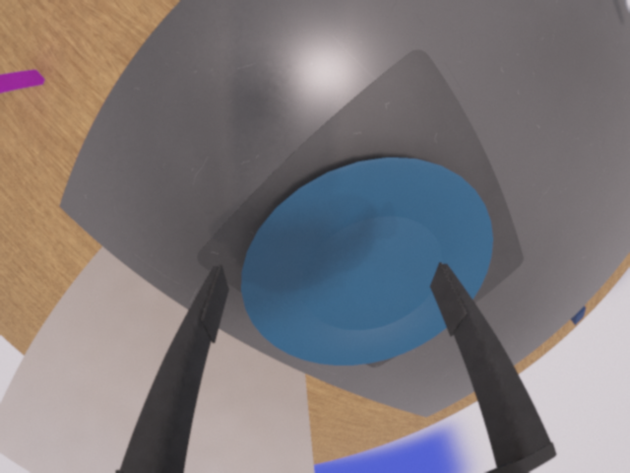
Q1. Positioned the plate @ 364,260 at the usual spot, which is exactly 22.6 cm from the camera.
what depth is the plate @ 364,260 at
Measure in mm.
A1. 226 mm

